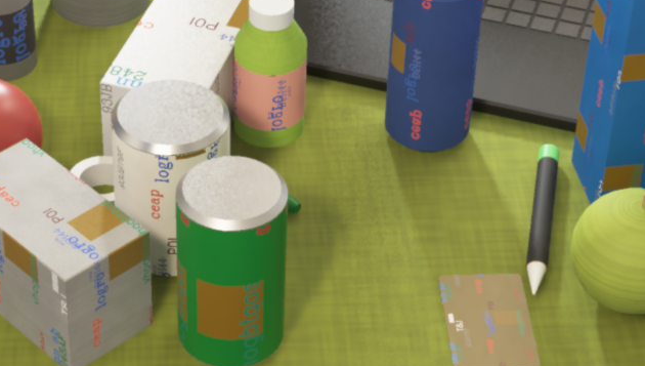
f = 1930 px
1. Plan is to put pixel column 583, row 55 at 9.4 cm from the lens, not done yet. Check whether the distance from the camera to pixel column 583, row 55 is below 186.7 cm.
yes
